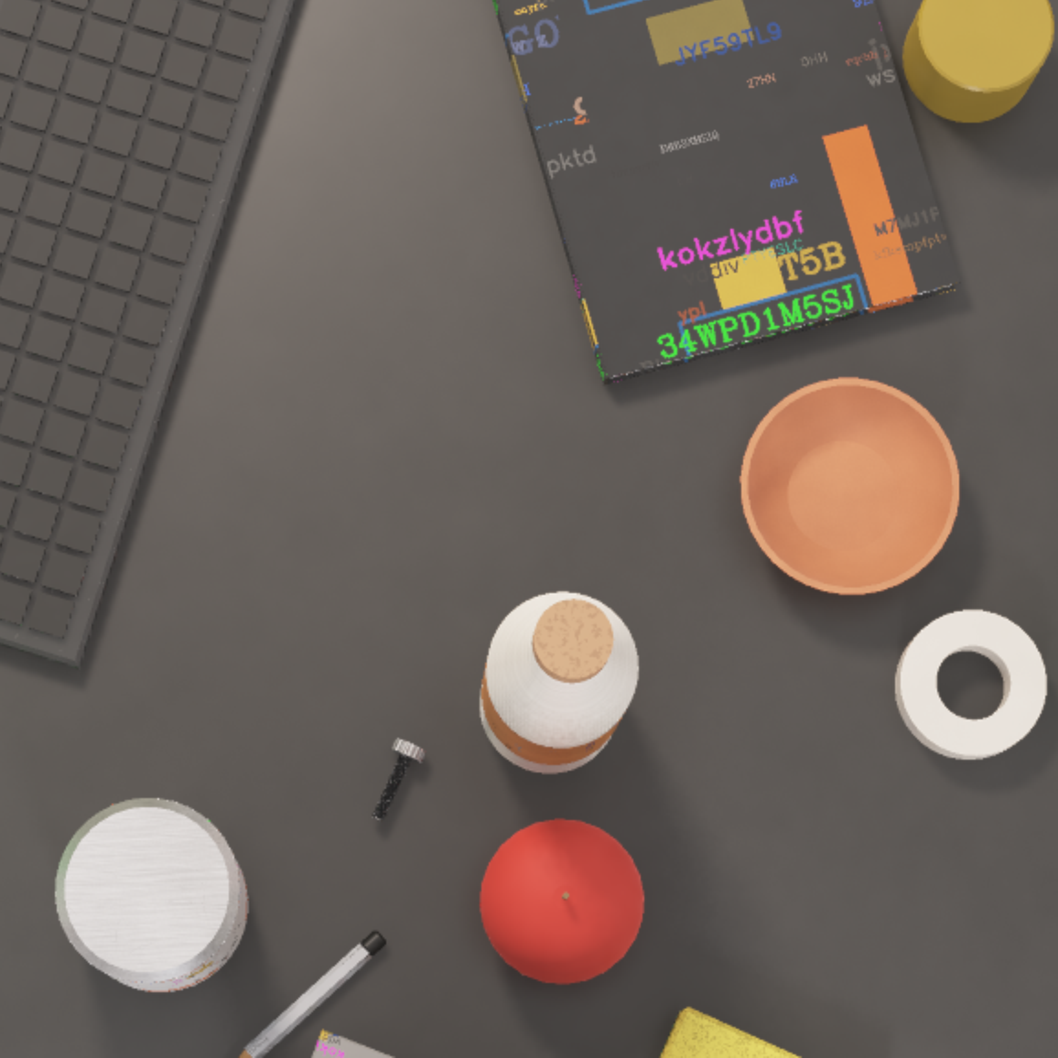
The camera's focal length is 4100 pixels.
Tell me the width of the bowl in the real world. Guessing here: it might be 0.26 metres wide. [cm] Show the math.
Distance ≈ 175.3 cm
Edge pixels: (742, 486), (958, 486)
Size in the image = 958 - 742 = 216 px
Real size = distance × size in the image / focal length = 175.3 × 216 / 4100 = 9.2 cm
